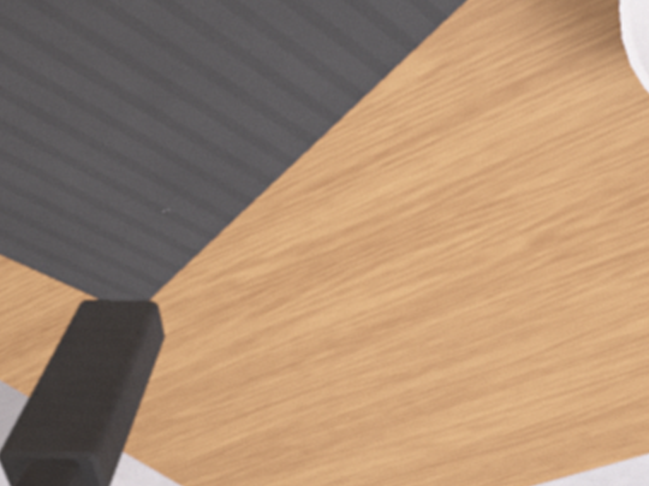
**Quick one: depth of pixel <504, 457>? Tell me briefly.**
54.2cm or so.

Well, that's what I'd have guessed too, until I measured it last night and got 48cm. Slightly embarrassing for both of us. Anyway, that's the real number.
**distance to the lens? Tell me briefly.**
Depth: 48cm.

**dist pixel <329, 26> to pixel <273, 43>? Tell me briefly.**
Straight line: 2.2cm.

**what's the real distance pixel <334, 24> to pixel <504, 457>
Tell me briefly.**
Straight line: 34cm.

